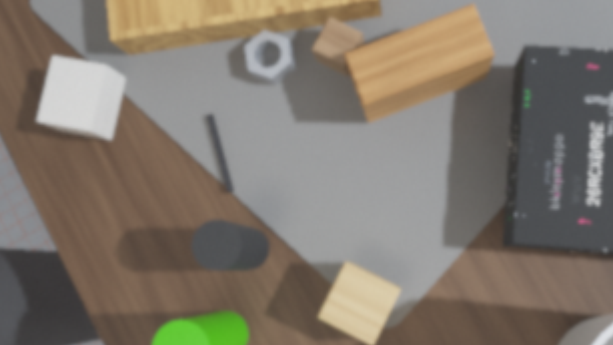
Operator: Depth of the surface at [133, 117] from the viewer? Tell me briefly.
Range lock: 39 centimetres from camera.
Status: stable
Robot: Depth: 39 centimetres.
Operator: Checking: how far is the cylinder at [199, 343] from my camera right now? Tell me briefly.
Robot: The camera is 29.1 centimetres from the cylinder at [199, 343].
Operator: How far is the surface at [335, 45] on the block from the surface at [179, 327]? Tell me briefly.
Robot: Straight line: 17.4 centimetres.
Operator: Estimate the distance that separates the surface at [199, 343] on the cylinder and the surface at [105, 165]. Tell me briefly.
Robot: I get 14.7 centimetres.
